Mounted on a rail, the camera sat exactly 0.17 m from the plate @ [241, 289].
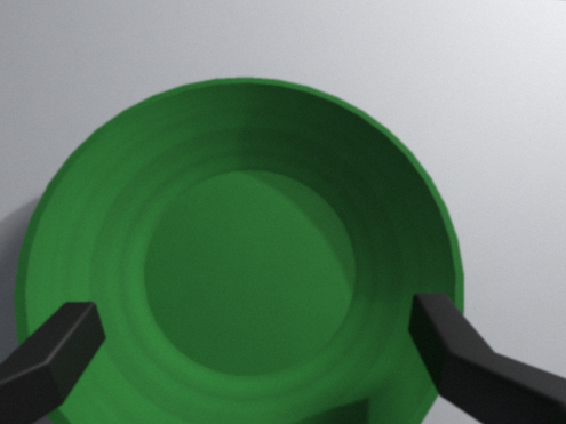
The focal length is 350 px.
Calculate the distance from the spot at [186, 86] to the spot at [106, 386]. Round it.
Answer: About 0.14 m
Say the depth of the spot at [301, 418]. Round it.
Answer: About 0.14 m
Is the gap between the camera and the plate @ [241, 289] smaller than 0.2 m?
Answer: Yes
